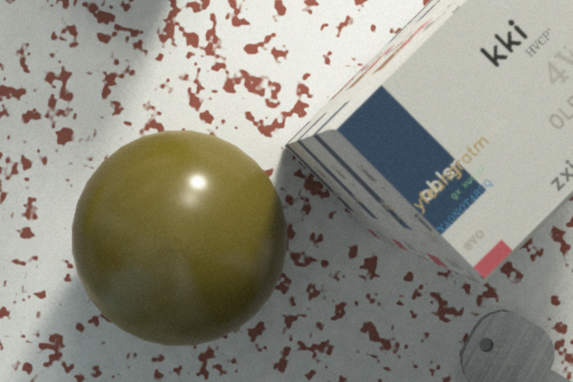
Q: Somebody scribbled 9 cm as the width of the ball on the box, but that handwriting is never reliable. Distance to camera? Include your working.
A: True span ~ 5.5 cm
Edge pixels: (72, 238), (287, 238)
Span in the image = 287 - 72 = 215 px
Focal length ~ 1370 px
Distance from the camera = focal length * true span / span in the image = 1370 * 5.5 / 215 = 35.0 cm
